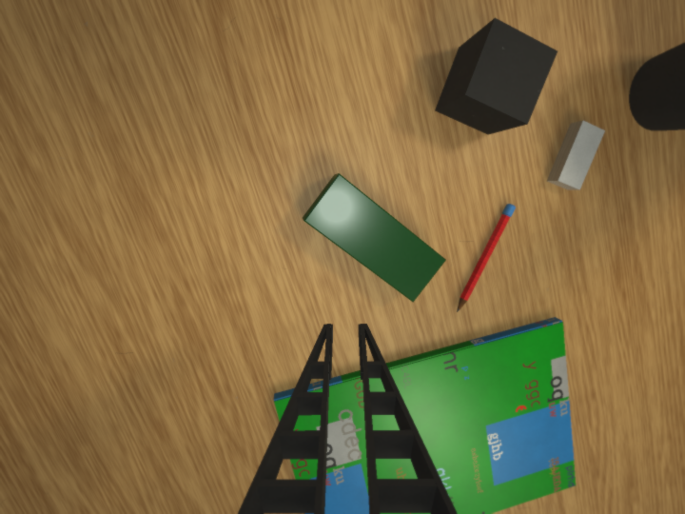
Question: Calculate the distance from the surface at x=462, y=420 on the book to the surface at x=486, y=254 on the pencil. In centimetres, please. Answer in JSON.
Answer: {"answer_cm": 13.8}

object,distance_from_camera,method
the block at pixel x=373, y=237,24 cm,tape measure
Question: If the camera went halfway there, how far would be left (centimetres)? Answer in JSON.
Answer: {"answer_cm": 12}

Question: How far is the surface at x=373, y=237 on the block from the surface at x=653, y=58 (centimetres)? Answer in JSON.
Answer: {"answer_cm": 24.9}

